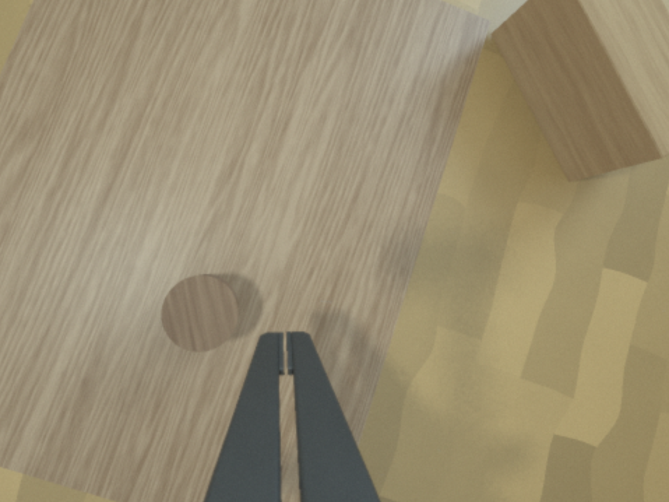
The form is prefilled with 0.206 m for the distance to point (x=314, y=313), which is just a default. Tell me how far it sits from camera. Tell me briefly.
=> The range from the camera to point (x=314, y=313) is 0.261 m.
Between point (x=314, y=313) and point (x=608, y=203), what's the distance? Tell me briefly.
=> A straight line from point (x=314, y=313) to point (x=608, y=203) would be 0.226 m long.
